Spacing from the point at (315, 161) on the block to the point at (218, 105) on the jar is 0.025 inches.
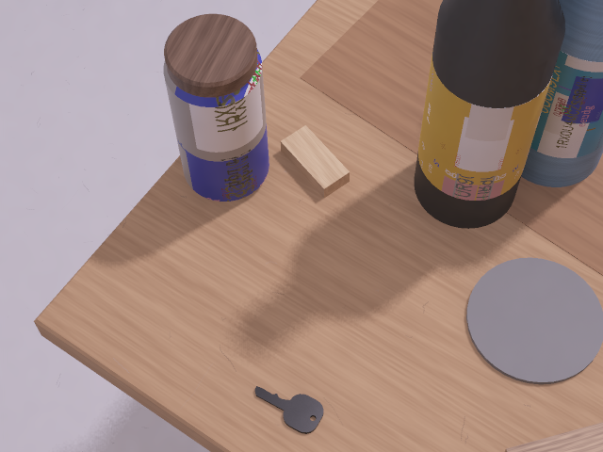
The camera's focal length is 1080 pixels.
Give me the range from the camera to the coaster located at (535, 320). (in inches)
Depth: 29.5 inches.
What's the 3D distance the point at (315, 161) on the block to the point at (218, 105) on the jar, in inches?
It looks closer to 5.2 inches, so I'd double-check that 0.025 inches.
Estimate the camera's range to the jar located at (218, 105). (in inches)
27.4 inches or so.
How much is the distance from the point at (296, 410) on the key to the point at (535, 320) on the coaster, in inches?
7 inches or so.
